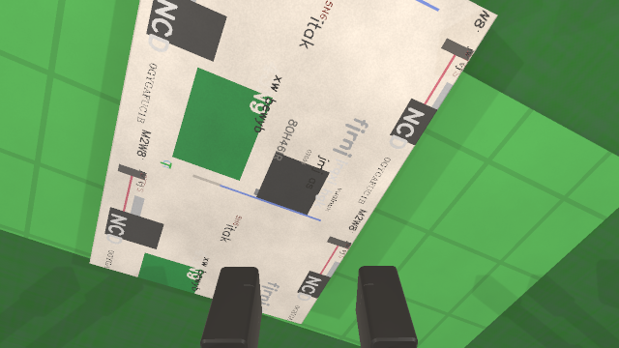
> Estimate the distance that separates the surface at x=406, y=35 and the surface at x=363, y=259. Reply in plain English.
Straight-line distance, the surface at x=406, y=35 to the surface at x=363, y=259: 15.6 cm.
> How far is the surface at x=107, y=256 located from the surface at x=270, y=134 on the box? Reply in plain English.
The Euclidean distance from the surface at x=270, y=134 on the box to the surface at x=107, y=256 measures 12.8 cm.
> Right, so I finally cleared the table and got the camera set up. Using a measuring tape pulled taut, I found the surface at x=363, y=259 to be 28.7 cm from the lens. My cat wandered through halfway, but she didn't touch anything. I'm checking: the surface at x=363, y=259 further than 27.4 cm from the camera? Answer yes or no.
yes
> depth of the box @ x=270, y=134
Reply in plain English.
The distance between the lens and the box @ x=270, y=134 is 20.3 cm.
